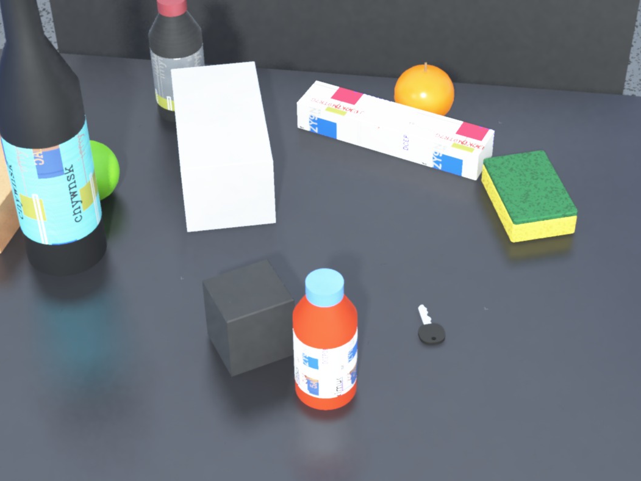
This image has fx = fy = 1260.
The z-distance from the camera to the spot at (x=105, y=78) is 1.406 meters.
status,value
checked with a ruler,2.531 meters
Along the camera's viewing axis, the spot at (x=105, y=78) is 2.531 meters out.
